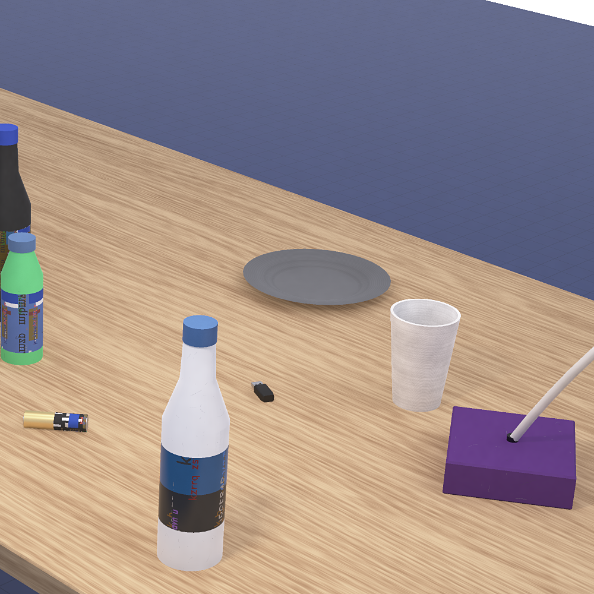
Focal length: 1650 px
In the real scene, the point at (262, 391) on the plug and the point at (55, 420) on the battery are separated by 0.24 meters, point to point.
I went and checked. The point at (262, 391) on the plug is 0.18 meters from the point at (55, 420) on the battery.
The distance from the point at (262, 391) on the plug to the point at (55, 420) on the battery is 0.18 meters.
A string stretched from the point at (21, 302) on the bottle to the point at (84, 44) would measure 3.03 meters.
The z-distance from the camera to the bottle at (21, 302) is 1.39 meters.
